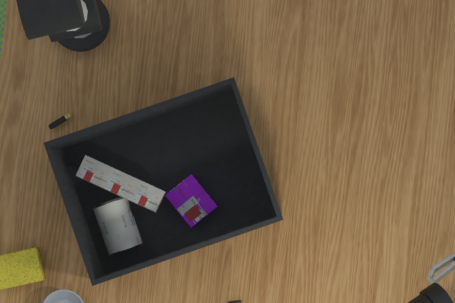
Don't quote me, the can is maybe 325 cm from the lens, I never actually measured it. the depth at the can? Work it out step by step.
Real size ≈ 7.3 cm
Opposite edges: (101, 231), (134, 220)
Size in the image = √((134 − 101)² + (231 − 220)²) = 35 px
Focal length ≈ 1840 px
Depth = focal length × real size / size in the image = 1840 × 7.3 / 35 = 383.8 cm
